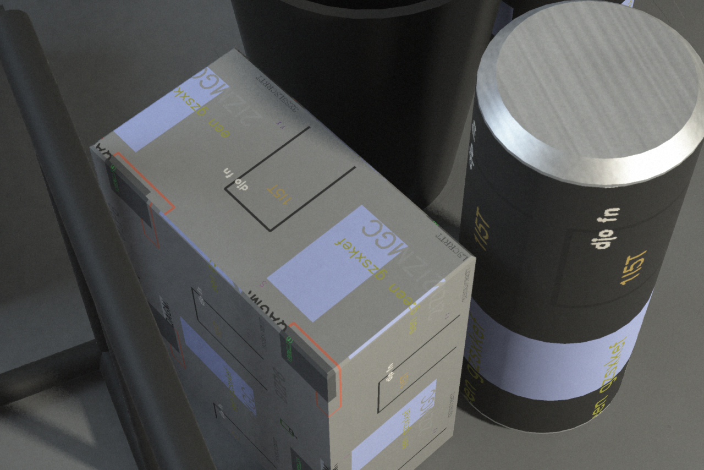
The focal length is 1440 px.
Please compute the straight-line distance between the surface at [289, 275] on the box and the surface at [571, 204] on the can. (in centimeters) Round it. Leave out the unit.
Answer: 7
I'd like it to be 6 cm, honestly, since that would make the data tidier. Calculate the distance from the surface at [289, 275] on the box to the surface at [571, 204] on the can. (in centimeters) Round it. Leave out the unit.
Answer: 7
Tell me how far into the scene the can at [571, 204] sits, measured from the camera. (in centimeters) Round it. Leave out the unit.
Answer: 32
